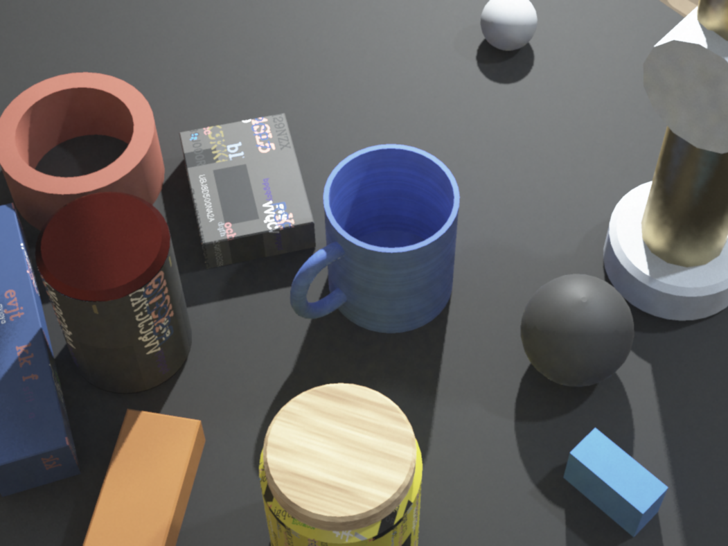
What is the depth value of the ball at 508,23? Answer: 922 mm.
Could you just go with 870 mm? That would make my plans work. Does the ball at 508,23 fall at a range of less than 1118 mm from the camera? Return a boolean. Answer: True
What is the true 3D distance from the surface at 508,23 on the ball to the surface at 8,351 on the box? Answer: 408 mm.
